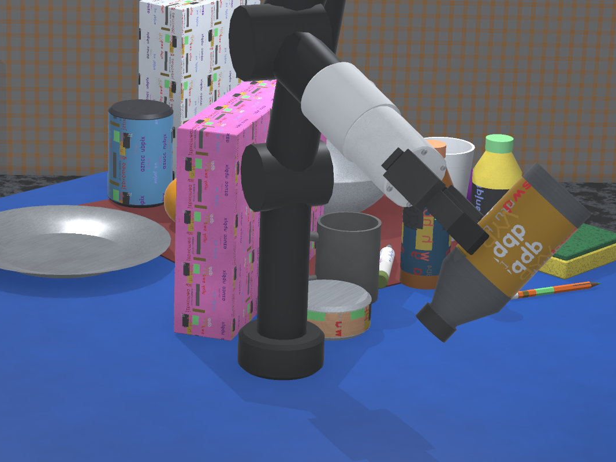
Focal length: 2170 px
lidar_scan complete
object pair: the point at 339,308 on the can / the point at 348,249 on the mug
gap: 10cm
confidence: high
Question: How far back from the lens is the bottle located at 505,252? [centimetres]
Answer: Depth: 169cm.

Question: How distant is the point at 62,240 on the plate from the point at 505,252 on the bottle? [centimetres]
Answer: It comes to 92cm.

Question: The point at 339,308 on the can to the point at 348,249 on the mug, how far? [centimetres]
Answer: Straight line: 10cm.

